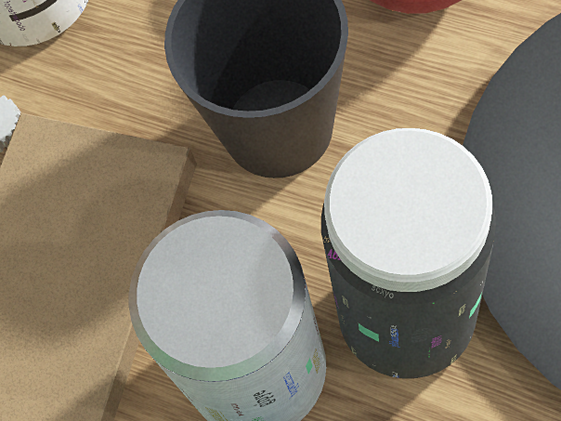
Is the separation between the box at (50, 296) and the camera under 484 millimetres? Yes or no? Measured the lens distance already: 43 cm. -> yes
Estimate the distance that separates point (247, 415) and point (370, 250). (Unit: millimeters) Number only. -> 91
